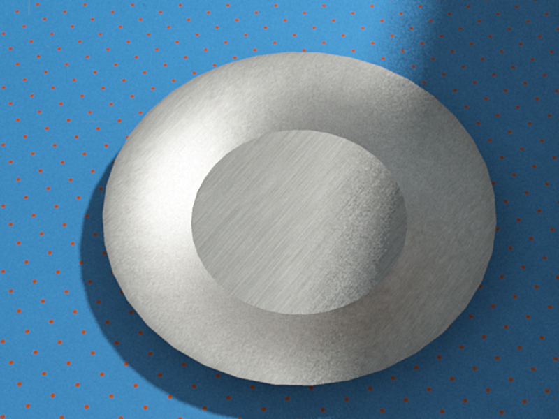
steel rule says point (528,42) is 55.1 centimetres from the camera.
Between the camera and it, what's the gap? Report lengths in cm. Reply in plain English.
Relative to the camera, point (528,42) sits at a depth of 55.1 centimetres.
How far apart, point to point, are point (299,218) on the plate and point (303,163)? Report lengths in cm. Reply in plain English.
The 3D distance between point (299,218) on the plate and point (303,163) comes to 2.8 centimetres.
